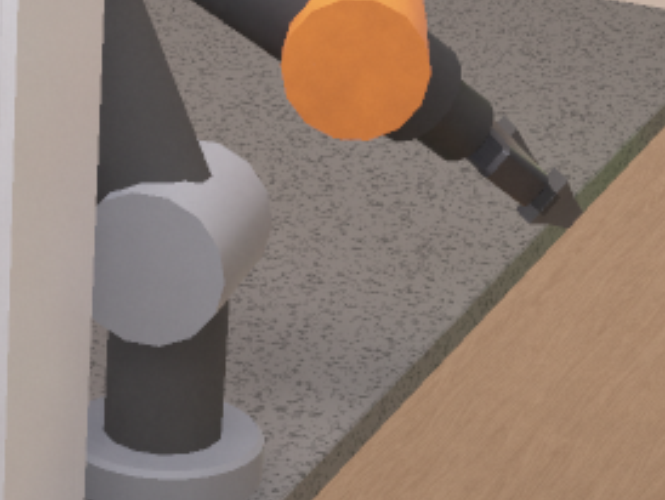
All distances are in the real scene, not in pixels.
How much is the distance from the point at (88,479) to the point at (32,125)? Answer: Approximately 0.39 m
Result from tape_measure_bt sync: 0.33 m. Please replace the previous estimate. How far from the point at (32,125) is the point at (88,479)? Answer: 0.33 m
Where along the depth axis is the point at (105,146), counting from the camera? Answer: Approximately 1.64 m
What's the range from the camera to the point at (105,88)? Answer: Approximately 1.63 m
